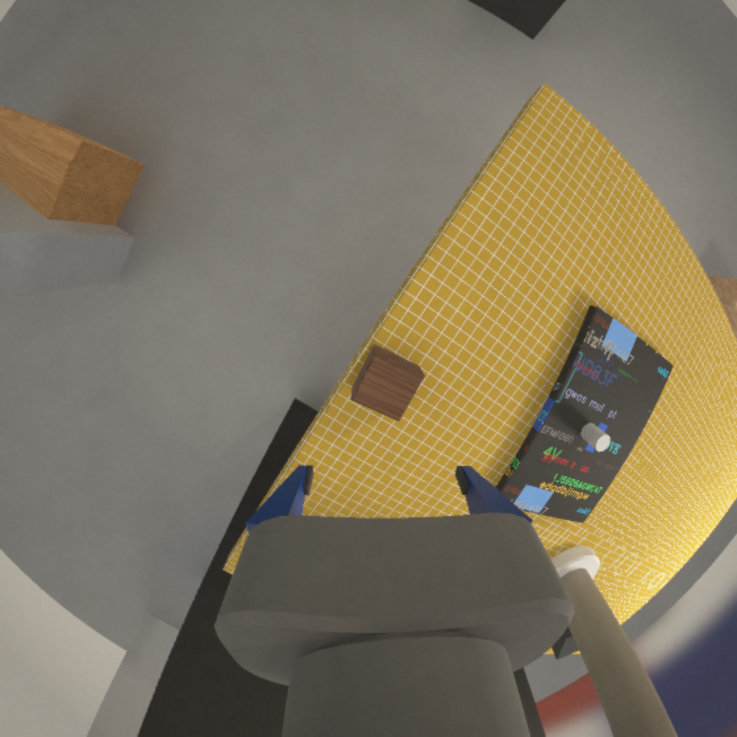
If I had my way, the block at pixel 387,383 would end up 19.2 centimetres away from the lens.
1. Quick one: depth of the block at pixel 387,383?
Estimated at 21.5 centimetres.
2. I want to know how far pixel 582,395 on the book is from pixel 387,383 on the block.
Roughly 16.7 centimetres.
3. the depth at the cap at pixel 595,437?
Roughly 22.7 centimetres from the viewpoint.
